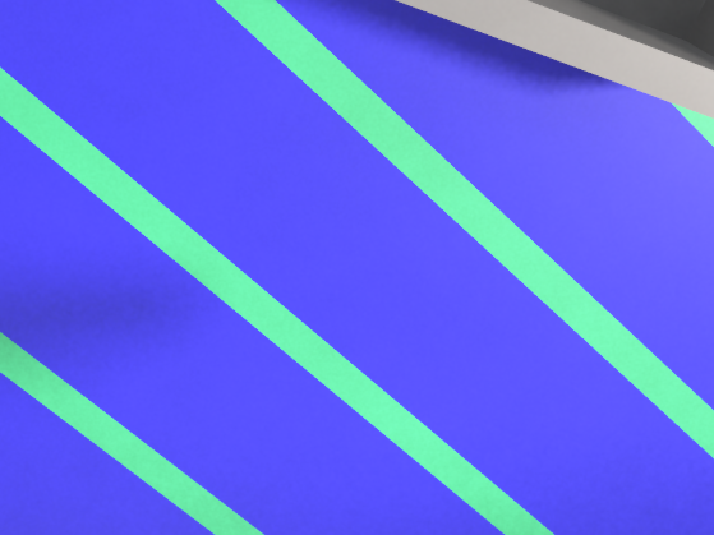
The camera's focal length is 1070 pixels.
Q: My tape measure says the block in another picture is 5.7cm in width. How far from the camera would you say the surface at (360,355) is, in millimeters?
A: roughly 240 mm
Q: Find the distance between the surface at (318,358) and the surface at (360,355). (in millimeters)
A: roughly 9 mm
